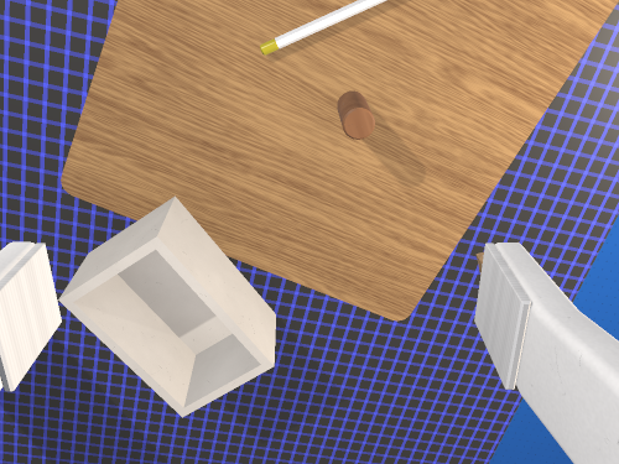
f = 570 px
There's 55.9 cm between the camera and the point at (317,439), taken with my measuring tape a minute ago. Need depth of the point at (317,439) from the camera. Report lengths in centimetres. 55.9 centimetres
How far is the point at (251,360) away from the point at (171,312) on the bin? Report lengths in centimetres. 8.8 centimetres
